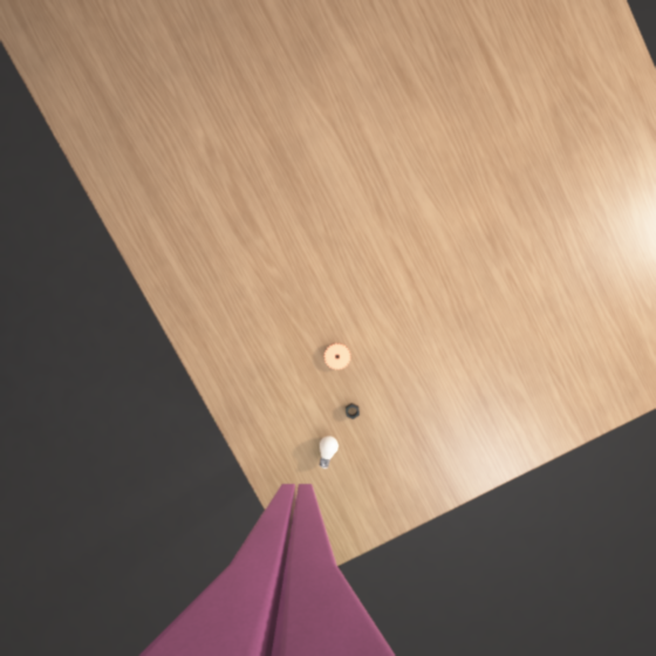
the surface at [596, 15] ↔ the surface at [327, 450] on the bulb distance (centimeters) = 57
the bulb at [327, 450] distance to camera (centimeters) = 43.2
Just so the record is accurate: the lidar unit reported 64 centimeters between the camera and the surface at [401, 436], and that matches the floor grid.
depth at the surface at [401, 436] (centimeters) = 64
